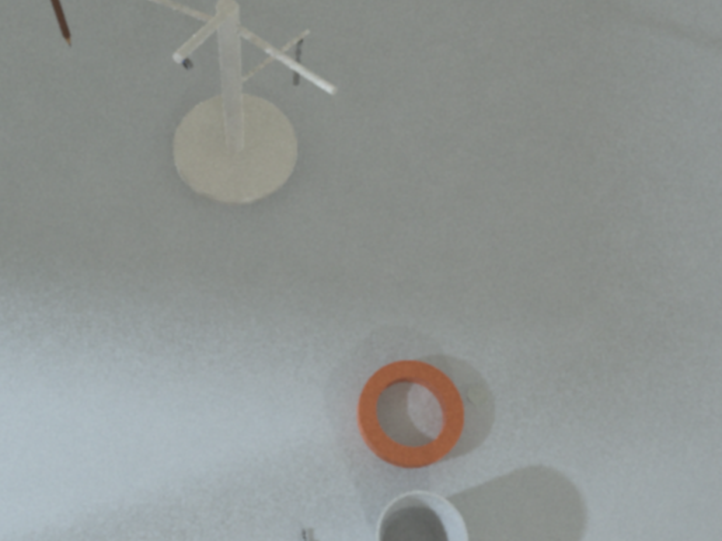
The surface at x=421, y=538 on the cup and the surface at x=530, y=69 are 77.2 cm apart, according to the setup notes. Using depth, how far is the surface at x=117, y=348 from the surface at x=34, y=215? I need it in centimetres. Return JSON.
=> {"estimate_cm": 25.2}
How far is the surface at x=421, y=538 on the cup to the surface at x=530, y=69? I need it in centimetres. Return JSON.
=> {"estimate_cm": 77.2}
